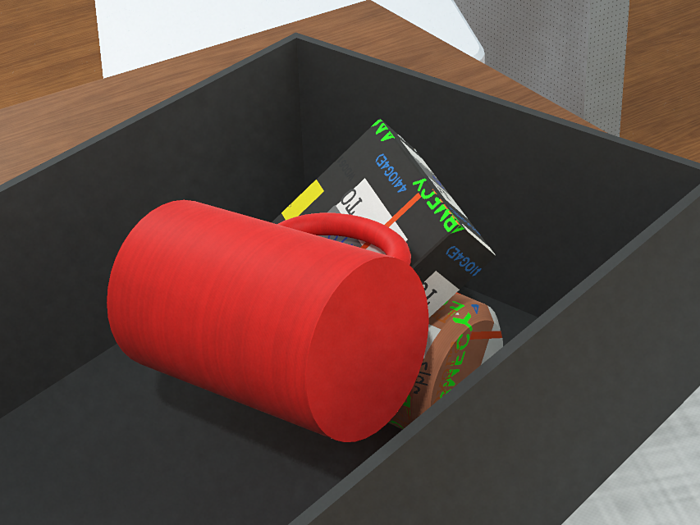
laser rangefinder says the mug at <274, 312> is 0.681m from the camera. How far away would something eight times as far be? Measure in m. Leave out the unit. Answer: 5.448
